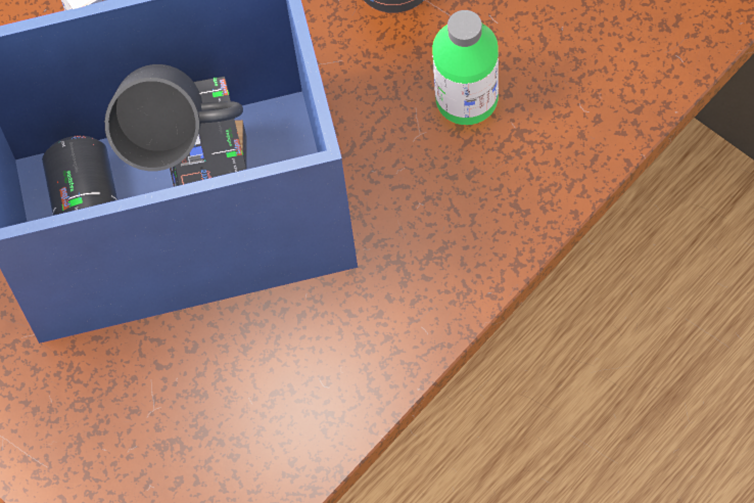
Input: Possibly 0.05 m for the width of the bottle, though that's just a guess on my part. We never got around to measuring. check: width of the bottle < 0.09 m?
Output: yep
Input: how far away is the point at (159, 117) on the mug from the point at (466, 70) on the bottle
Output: Around 0.28 m.
